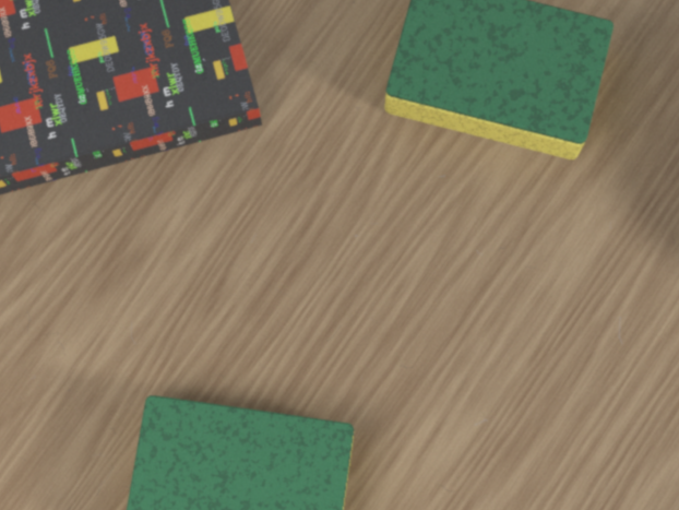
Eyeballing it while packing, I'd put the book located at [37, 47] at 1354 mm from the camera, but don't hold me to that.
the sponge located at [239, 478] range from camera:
738 mm.
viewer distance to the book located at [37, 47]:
786 mm.
